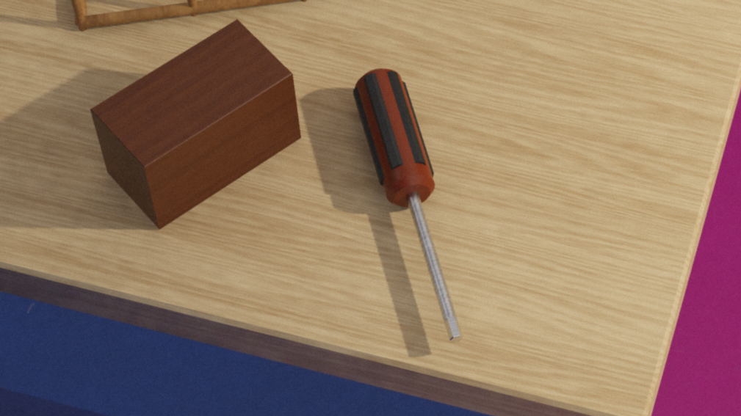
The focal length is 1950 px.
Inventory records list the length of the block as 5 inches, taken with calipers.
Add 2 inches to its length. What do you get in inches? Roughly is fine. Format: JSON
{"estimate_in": 7}

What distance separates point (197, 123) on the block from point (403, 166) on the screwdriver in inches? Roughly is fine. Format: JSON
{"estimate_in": 5}

